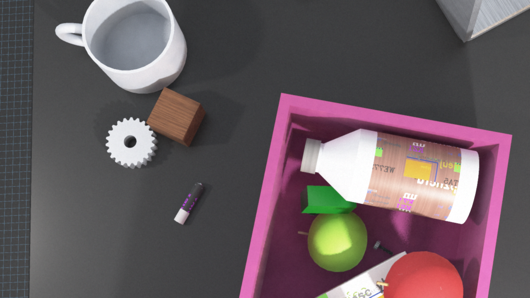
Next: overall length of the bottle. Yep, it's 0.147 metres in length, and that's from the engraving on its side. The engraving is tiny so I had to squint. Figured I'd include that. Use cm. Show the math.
Actual size = 14.7 cm, as given
So the length is 14.7 cm.
